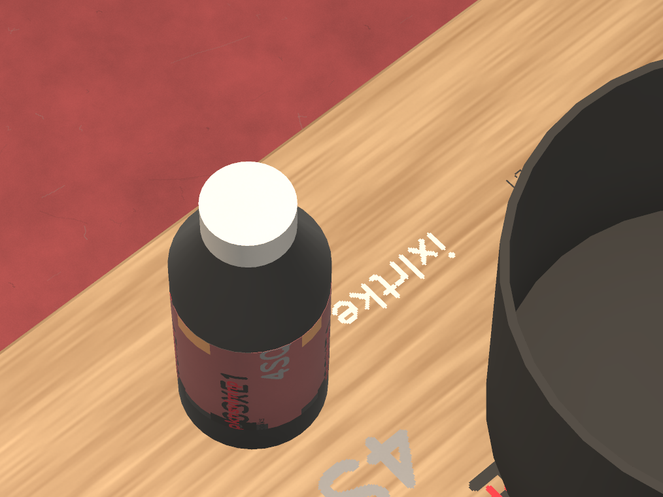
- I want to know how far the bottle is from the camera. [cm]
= 73
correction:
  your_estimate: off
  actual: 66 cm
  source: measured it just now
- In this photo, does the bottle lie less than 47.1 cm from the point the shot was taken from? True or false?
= False
